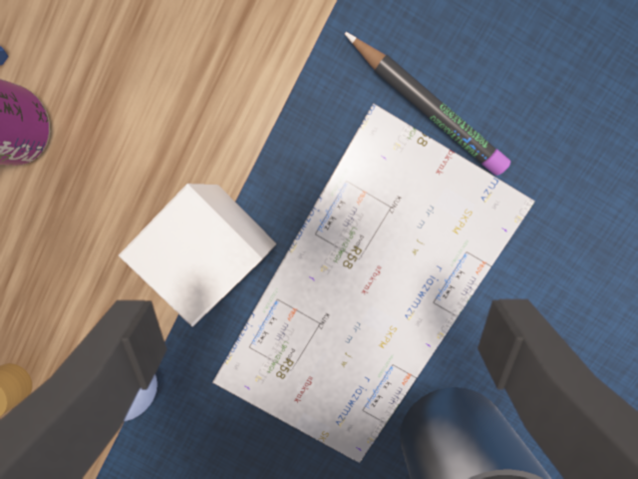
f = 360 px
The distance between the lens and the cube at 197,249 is 7.5 in.
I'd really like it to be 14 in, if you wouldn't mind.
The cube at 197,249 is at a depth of 7.5 in.
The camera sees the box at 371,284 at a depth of 8.4 in.
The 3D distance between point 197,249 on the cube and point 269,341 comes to 2.9 in.
